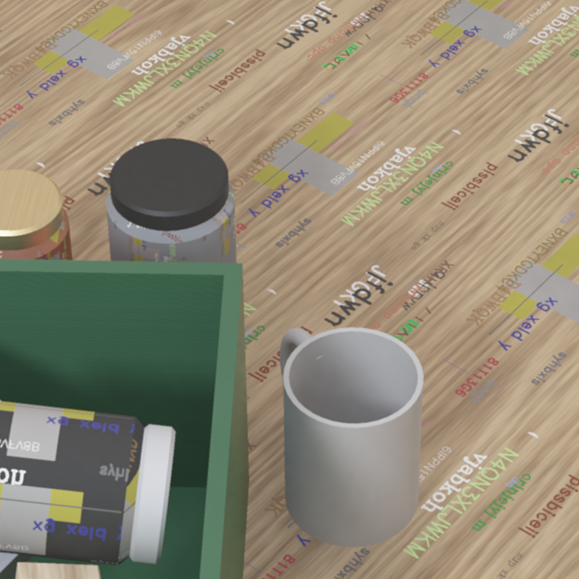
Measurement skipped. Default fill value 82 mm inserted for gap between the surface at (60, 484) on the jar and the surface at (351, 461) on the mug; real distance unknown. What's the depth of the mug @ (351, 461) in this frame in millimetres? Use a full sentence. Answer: The z-distance from the camera to the mug @ (351, 461) is 1289 mm.
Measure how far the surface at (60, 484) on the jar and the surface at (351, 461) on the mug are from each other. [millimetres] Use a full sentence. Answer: The distance from the surface at (60, 484) on the jar to the surface at (351, 461) on the mug is 215 mm.
